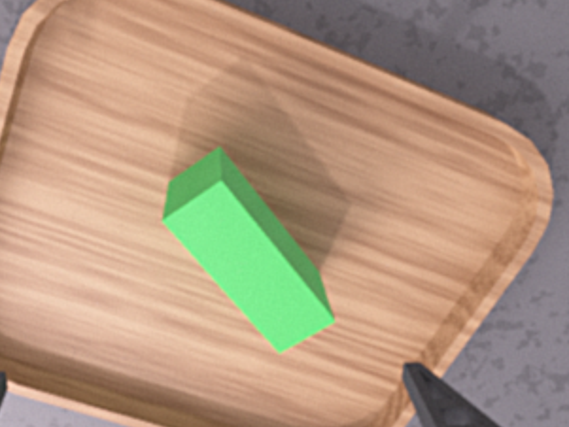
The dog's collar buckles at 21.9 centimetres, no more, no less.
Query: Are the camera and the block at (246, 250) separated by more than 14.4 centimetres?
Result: Yes.
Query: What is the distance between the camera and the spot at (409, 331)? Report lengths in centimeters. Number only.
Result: 23.2
